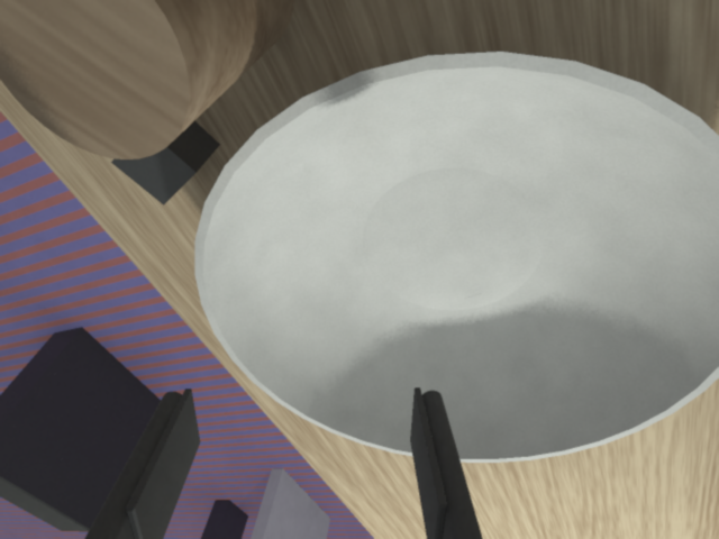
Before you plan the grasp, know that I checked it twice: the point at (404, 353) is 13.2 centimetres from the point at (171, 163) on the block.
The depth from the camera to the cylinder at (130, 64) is 8.3 centimetres.
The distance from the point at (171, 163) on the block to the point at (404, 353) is 13.2 centimetres.
